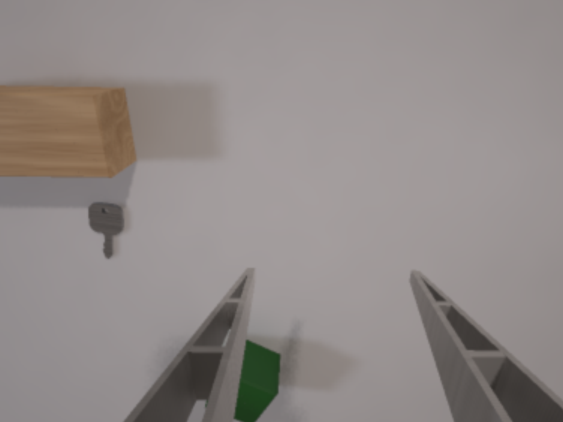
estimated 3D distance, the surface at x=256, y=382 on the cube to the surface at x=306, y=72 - 20 centimeters.
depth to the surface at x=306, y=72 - 19.9 centimeters.
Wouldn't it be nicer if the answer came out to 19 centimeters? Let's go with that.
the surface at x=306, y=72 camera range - 19.9 centimeters.
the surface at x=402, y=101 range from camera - 20.2 centimeters.
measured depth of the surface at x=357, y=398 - 30 centimeters.
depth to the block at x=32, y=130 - 18.5 centimeters.
